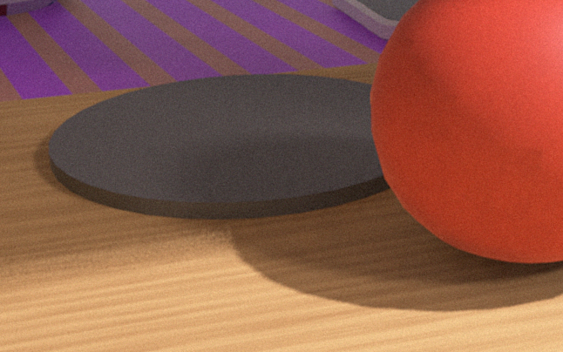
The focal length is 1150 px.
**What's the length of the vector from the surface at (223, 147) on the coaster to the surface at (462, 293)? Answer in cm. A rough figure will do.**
9 cm

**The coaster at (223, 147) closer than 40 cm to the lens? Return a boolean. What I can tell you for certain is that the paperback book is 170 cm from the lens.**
true

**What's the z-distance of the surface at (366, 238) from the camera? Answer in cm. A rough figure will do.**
24 cm

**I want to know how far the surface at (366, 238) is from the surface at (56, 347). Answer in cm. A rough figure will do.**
7 cm

